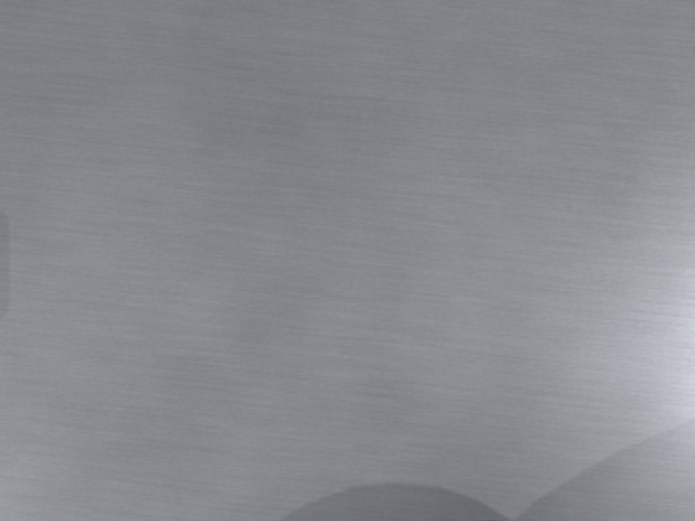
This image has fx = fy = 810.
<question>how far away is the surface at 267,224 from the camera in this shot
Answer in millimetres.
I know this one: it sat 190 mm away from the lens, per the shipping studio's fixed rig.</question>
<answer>190</answer>
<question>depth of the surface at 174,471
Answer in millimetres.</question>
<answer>189</answer>
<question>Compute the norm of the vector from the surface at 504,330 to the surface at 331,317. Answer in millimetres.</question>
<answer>40</answer>
